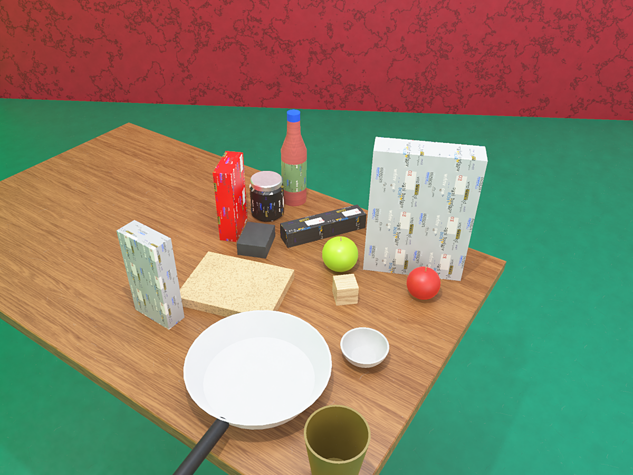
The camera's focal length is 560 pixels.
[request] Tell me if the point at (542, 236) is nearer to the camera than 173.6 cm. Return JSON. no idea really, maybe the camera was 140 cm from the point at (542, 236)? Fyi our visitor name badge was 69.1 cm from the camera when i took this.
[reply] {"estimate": false}
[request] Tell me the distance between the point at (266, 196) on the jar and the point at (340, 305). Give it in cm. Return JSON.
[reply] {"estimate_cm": 32.4}
